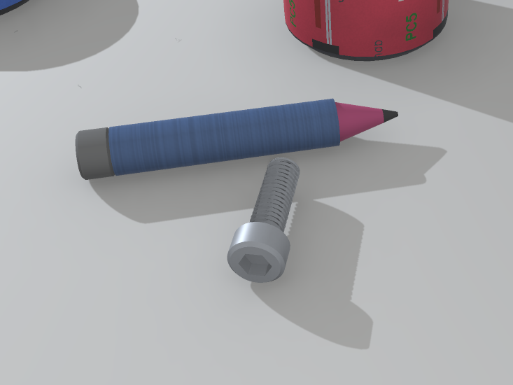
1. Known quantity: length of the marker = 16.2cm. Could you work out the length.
16.2cm
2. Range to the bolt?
39.2cm
